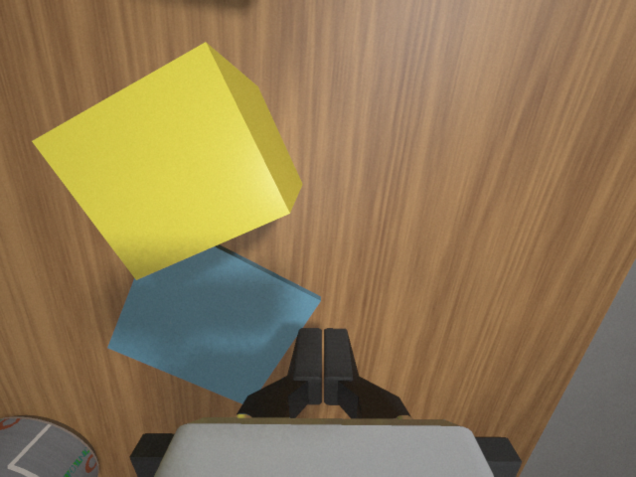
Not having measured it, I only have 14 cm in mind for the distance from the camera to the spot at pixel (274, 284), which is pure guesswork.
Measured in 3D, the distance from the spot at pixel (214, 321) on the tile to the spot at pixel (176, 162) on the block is 9.4 cm.
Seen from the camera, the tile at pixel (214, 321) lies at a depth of 13.4 cm.
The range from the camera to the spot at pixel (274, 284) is 12.7 cm.
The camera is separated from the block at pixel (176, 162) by 6.5 cm.
